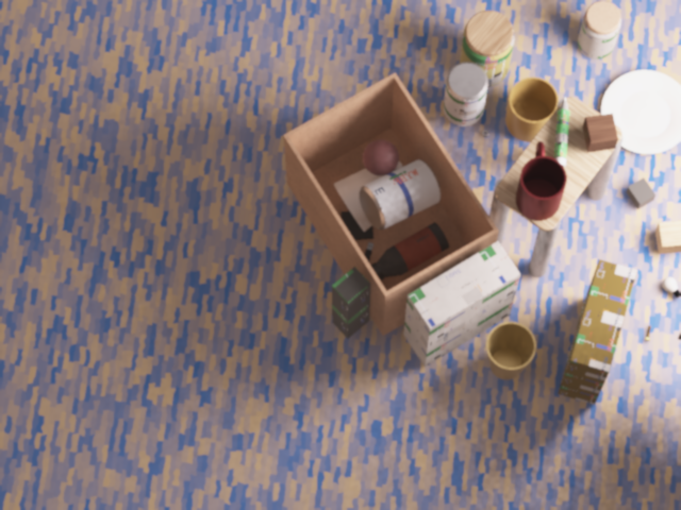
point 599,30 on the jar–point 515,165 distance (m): 0.34
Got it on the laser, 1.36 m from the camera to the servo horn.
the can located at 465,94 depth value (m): 3.54
